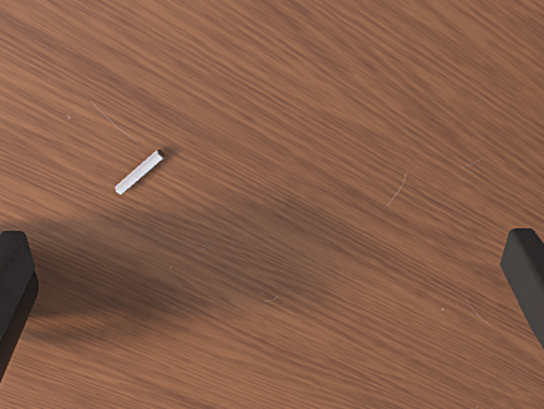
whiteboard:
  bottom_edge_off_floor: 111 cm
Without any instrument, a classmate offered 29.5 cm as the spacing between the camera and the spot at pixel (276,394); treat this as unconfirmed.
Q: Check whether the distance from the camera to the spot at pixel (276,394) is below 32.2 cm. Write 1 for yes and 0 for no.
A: 0
